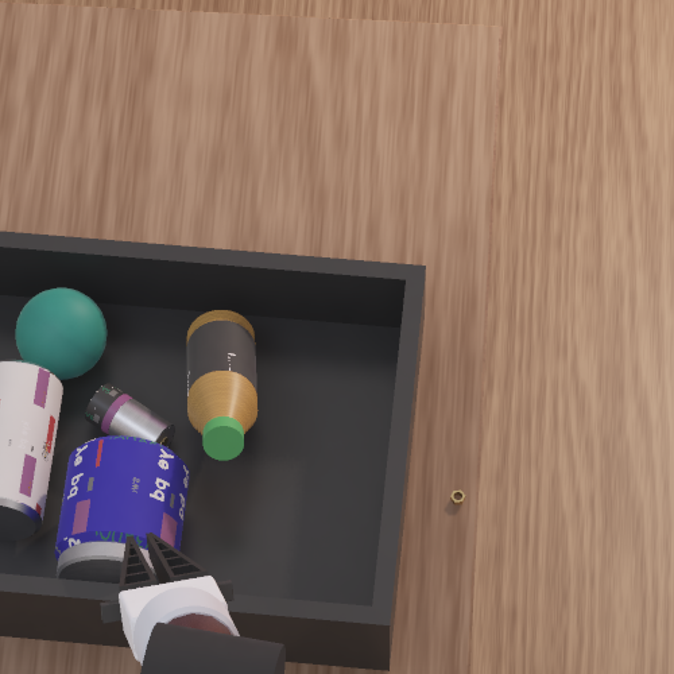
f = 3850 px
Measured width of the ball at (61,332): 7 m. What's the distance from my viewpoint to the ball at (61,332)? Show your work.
7 m can't be right, so I'll go by the picture.
Real size: about 6.8 cm
Endpoints: (22, 310), (101, 353)
Apparent size = sqrt((101 - 22)^2 + (353 - 310)^2) = 90 px
Distance = focal length * real size / apparent size = 3850 * 6.8 / 90 = 290.9 cm
